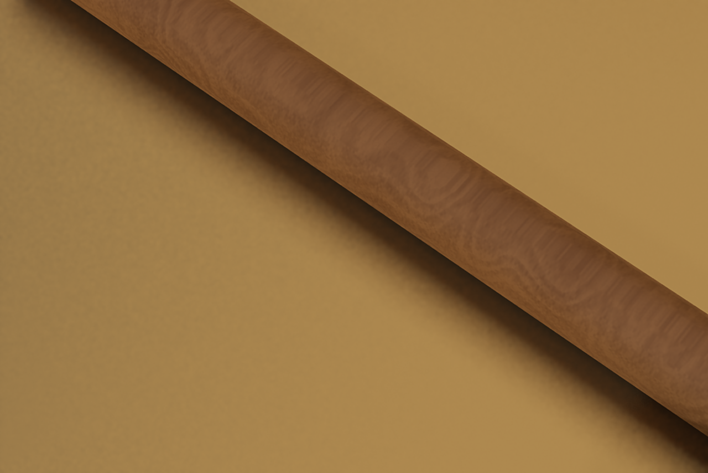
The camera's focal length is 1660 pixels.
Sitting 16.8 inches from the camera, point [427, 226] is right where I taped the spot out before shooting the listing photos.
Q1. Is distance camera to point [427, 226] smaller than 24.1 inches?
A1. yes

